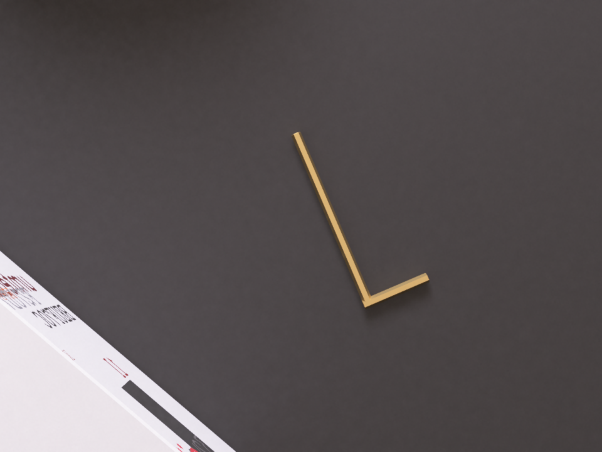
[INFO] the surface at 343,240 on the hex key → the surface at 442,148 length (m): 0.049
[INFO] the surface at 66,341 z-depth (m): 0.368
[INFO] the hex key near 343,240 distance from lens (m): 0.426
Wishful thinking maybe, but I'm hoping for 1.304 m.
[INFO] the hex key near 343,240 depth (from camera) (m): 0.426
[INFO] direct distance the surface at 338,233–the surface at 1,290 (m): 0.123
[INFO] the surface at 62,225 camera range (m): 0.426
